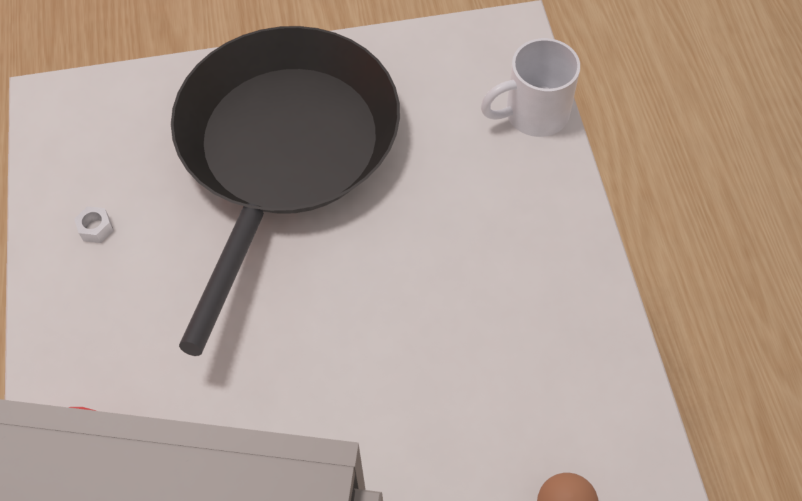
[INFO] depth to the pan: 108.6 centimeters
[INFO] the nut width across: 3.3 centimeters
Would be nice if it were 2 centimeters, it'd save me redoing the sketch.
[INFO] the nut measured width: 3.3 centimeters
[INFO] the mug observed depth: 103.6 centimeters
